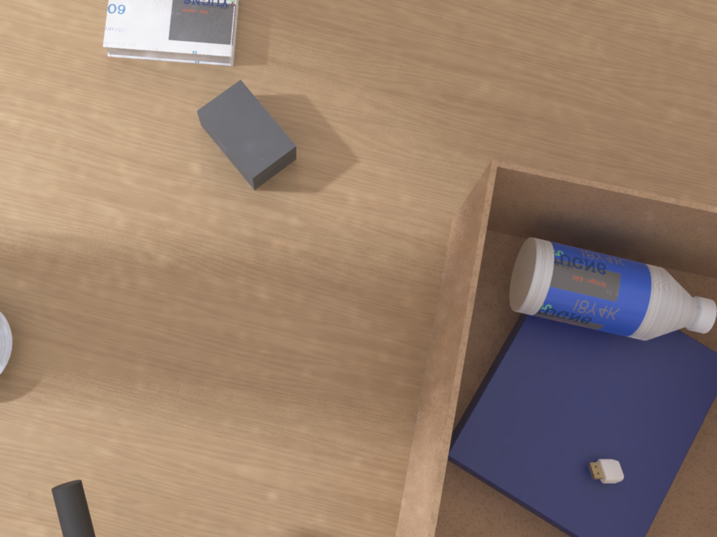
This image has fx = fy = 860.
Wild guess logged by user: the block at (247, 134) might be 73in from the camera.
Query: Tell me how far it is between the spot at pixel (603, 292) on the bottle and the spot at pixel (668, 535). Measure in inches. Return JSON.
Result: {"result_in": 9}
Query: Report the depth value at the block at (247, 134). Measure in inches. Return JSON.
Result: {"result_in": 31}
